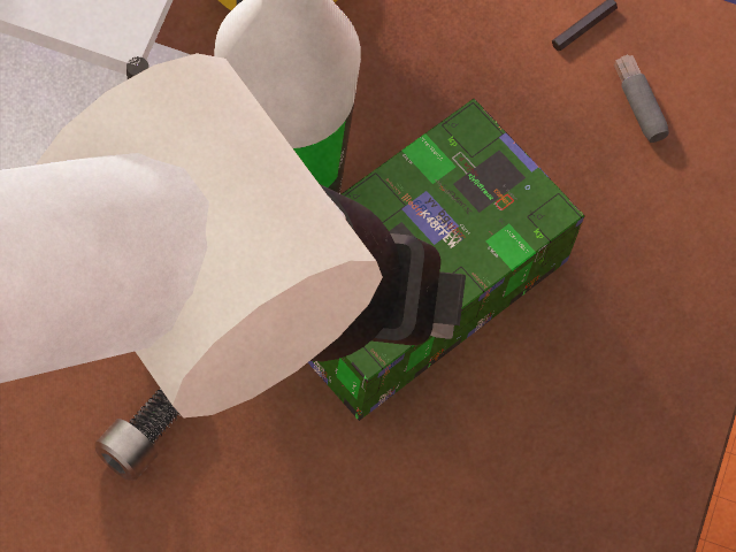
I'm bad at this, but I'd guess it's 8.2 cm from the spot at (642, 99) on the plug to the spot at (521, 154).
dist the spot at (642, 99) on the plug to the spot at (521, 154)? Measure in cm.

It's about 11.8 cm.

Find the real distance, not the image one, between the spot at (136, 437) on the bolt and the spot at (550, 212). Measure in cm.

Straight line: 26.6 cm.

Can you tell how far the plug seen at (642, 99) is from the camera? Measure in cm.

Estimated at 134.7 cm.

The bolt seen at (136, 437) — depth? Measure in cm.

The camera is 121.5 cm from the bolt seen at (136, 437).

